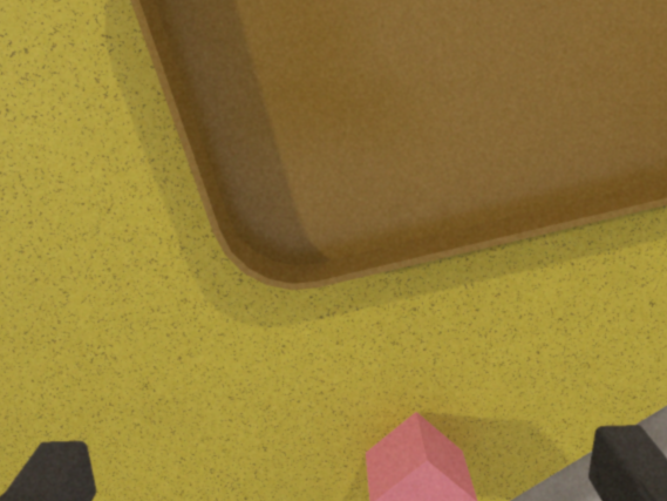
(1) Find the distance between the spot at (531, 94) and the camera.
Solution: Roughly 9.6 inches
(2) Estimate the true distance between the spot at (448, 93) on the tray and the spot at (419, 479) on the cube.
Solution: Roughly 6.8 inches
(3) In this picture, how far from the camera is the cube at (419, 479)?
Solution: Roughly 10.8 inches
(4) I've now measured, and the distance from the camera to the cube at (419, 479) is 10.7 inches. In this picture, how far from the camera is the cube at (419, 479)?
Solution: 10.7 inches
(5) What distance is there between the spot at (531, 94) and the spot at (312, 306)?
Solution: Roughly 5.2 inches
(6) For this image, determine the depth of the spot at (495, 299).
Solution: Roughly 11 inches
